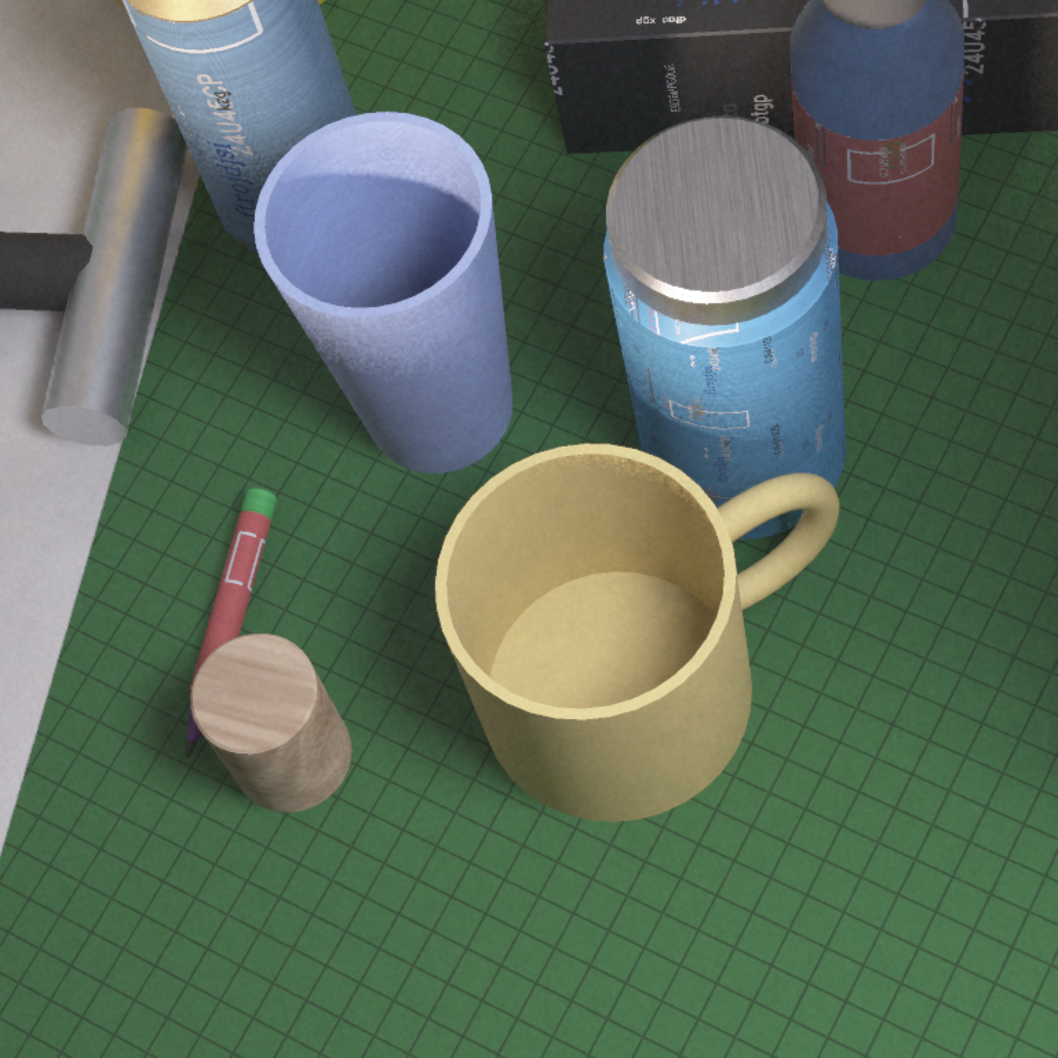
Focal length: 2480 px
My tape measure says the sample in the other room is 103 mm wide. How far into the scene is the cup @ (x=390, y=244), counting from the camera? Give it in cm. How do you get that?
Real span ≈ 6.0 cm
Edges: (316, 346), (495, 233)
Span in the image = sqrt((495 - 316)^2 + (346 - 233)^2) = 212 px
Depth = focal length * real span / span in the image = 2480 * 6.0 / 212 = 70.2 cm
